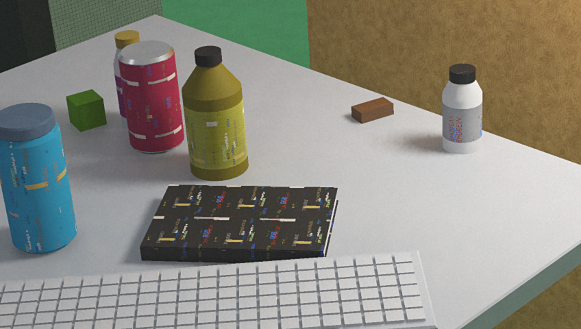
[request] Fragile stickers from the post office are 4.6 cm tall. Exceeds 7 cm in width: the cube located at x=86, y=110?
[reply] No.
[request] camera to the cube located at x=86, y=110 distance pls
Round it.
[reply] 150 cm.
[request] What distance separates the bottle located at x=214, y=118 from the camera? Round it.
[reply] 134 cm.
